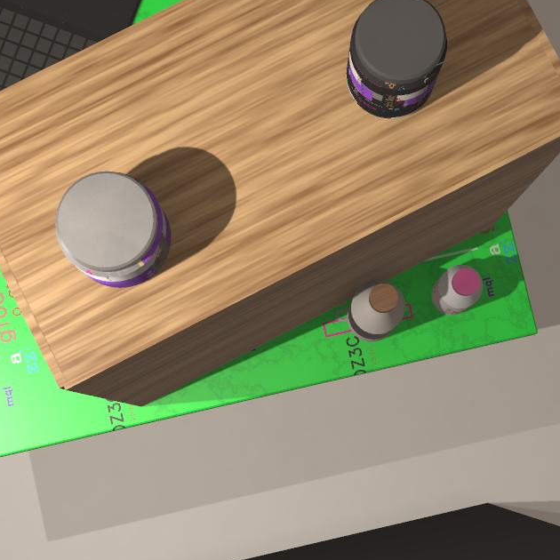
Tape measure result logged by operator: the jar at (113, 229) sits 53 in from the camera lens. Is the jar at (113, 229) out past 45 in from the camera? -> Yes.
